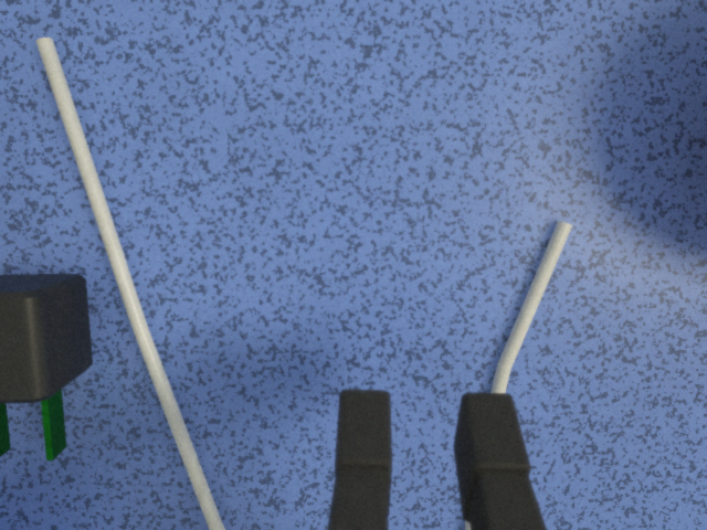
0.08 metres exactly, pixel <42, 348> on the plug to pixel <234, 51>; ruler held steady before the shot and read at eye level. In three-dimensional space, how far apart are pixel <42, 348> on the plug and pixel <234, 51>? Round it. Between pixel <42, 348> on the plug and pixel <234, 51>, the distance is 0.08 metres.
